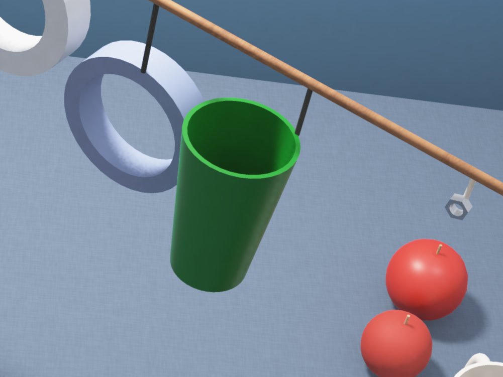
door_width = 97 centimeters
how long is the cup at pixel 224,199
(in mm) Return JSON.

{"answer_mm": 123}

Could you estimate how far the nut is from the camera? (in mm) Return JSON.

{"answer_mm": 847}

